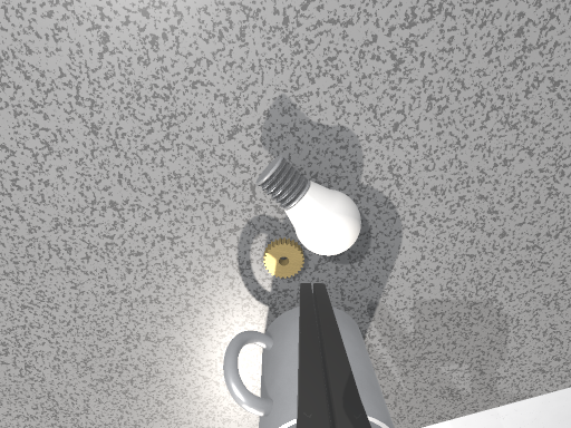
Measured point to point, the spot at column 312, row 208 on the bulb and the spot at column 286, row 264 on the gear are 2.6 in apart.
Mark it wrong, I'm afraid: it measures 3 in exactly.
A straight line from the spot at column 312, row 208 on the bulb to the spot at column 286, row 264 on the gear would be 3 in long.
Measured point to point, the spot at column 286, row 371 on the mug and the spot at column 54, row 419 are 12.1 in apart.
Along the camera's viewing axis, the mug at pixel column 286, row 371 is 9.4 in out.
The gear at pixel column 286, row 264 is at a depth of 10.7 in.
